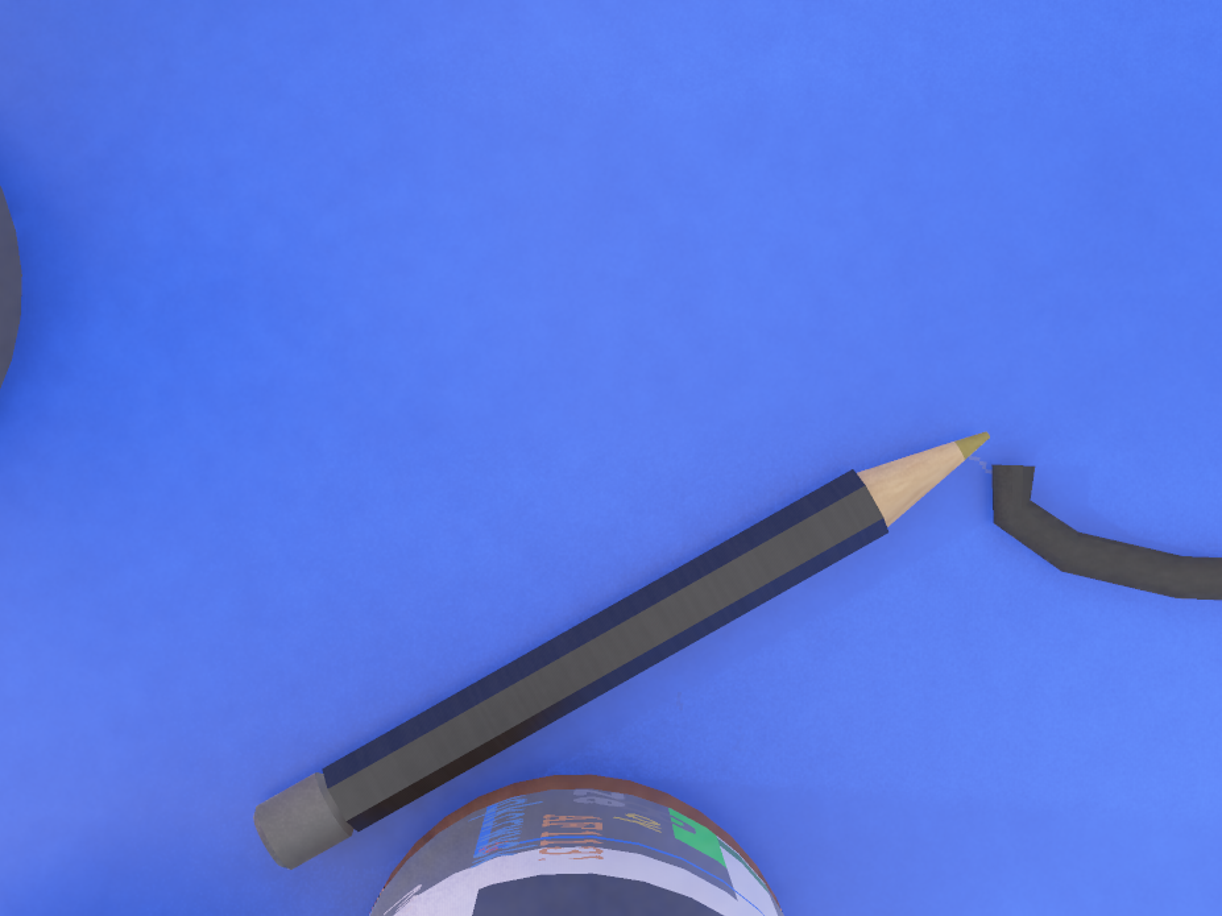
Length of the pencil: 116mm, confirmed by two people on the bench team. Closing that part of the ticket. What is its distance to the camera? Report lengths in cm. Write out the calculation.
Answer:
Physical size ≈ 11.6 cm, as given
Edge pixels: (264, 843), (987, 434)
Apparent size = sqrt((987 - 264)^2 + (843 - 434)^2) = 831 px
Focal length ≈ 2410 px
Distance = focal length * physical size / apparent size = 2410 * 11.6 / 831 = 33.6 cm
